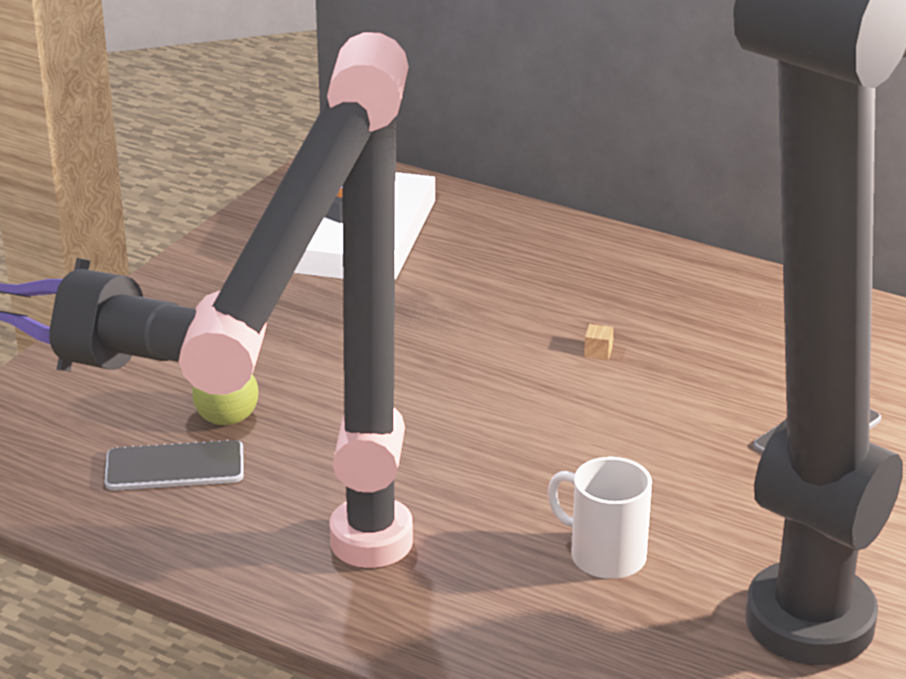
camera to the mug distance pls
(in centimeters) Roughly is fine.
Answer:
The mug sits 195 centimeters from the camera.
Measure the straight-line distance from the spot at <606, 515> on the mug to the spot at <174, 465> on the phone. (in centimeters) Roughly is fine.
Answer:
From the spot at <606, 515> on the mug to the spot at <174, 465> on the phone it is 51 centimeters.
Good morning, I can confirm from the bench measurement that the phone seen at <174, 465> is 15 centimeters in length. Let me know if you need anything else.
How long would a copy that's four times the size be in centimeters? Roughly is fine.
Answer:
That comes to 60 centimeters.
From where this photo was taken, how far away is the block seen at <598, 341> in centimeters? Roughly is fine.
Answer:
Along the camera's viewing axis, the block seen at <598, 341> is 232 centimeters out.
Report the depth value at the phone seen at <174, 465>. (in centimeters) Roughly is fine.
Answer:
The depth of the phone seen at <174, 465> is 212 centimeters.
